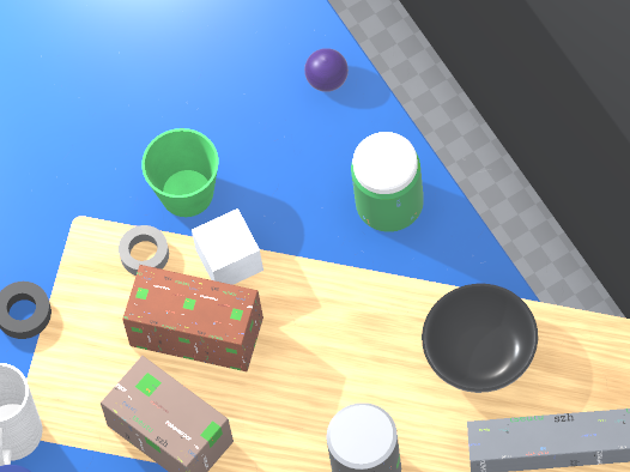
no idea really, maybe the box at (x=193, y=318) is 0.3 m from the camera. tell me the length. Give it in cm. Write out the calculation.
Depth ≈ 418.9 cm
Opposite edges: (127, 303), (258, 332)
Size in the image = sqrt((258 - 127)^2 + (332 - 303)^2) = 134 px
Focal length ≈ 3900 px
Actual size = depth * size in the image / focal length = 418.9 * 134 / 3900 = 14.4 cm
